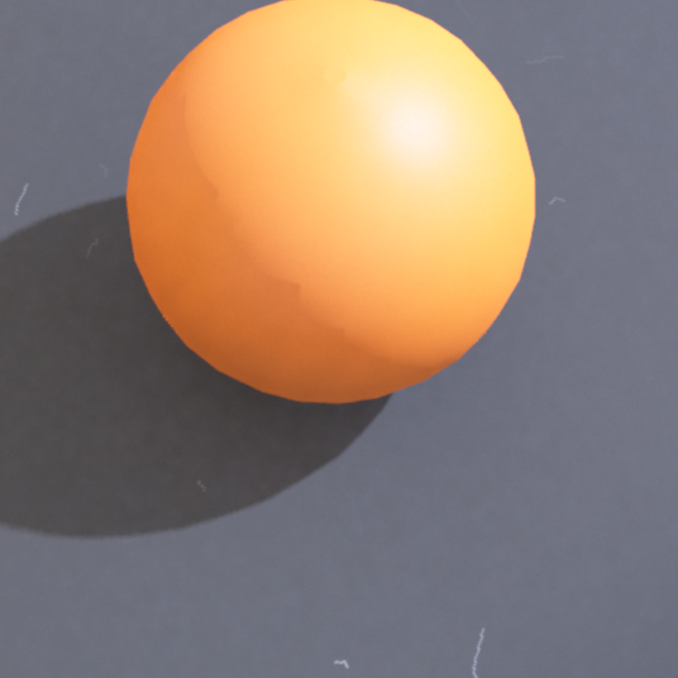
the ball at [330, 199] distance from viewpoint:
334 mm
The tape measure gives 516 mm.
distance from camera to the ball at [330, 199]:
516 mm
